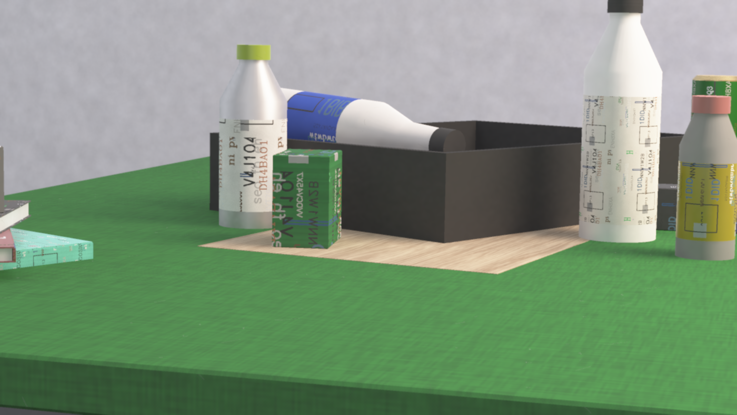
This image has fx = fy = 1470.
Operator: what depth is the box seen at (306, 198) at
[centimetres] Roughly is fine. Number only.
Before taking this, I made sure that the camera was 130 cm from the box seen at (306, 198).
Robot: 130
